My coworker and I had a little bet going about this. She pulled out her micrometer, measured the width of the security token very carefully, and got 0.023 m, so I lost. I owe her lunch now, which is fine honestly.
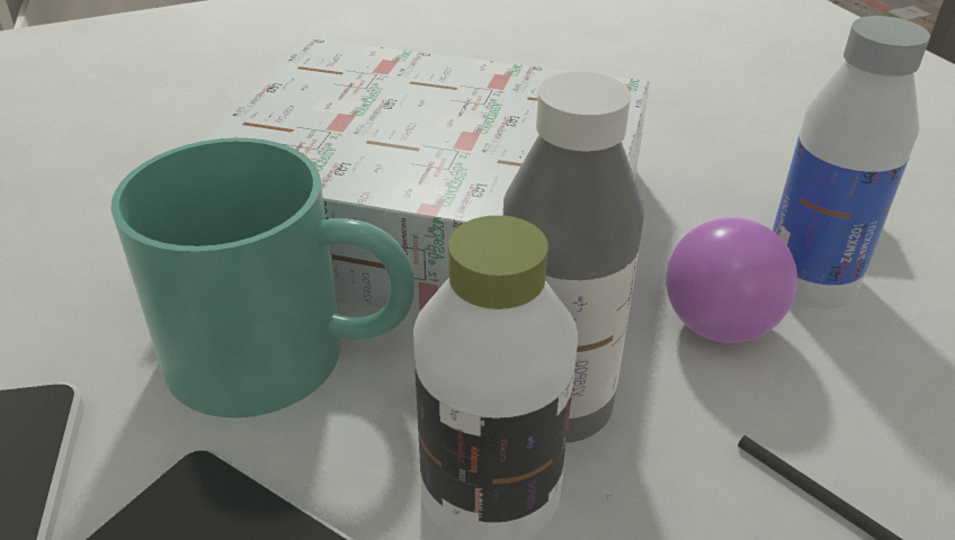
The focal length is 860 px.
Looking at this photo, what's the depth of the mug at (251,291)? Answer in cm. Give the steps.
Real size ≈ 9.8 cm
Edge pixels: (141, 306), (382, 230)
Size in pixels = sqrt((382 - 141)^2 + (306 - 230)^2) = 253 px
Depth = focal length * real size / size in pixels = 860 * 9.8 / 253 = 33.3 cm
